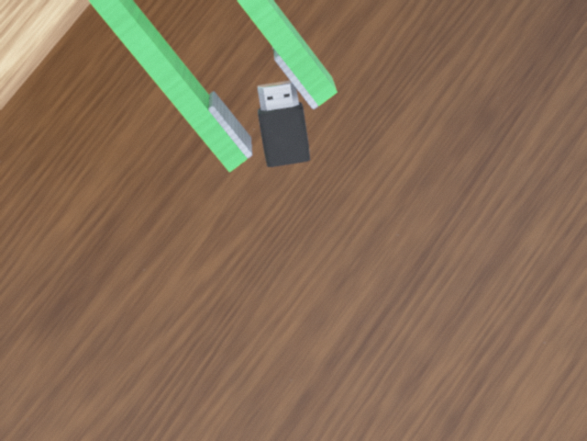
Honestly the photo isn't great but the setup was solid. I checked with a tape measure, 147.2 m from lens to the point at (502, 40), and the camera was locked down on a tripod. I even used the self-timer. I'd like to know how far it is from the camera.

That 147.2 m doesn't fit this picture. I'd estimate 147.2 cm.

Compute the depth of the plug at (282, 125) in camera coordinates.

around 42.9 cm

